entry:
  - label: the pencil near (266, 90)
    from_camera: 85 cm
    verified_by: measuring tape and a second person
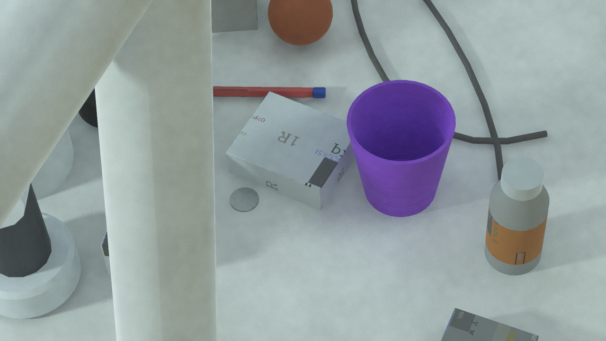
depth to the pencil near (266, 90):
85 cm
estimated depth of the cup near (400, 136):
80.5 cm
